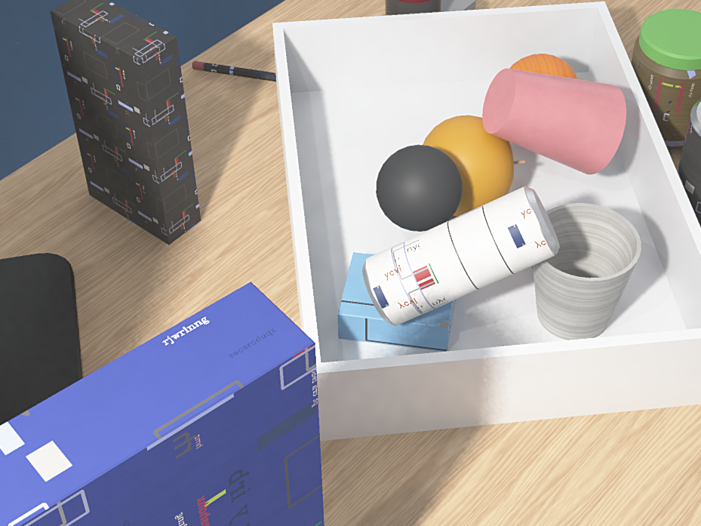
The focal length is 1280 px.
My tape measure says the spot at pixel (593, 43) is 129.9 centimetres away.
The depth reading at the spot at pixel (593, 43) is 129.9 centimetres.
